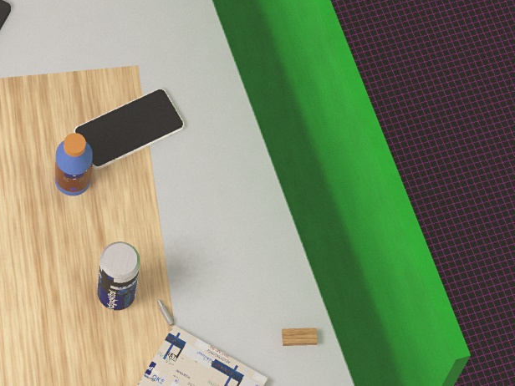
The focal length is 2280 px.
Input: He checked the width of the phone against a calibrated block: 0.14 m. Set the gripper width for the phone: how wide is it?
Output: 0.14 m, going by the figure you gave.
